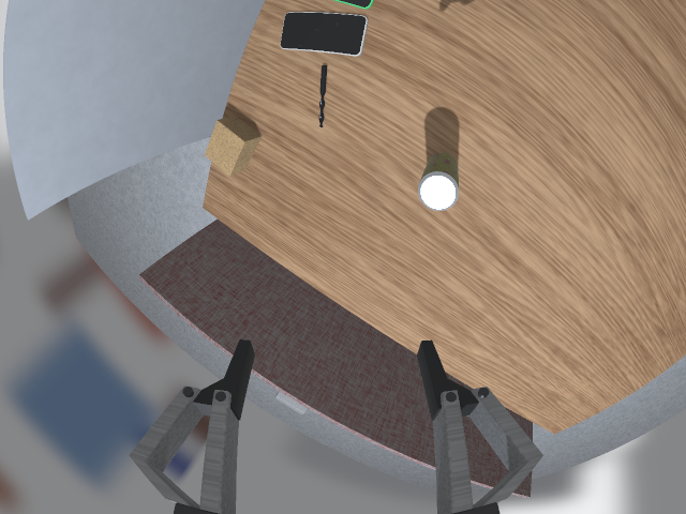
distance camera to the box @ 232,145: 498 millimetres.
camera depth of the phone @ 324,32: 374 millimetres.
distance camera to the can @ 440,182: 330 millimetres.
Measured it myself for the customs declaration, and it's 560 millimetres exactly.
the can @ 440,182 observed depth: 560 millimetres.
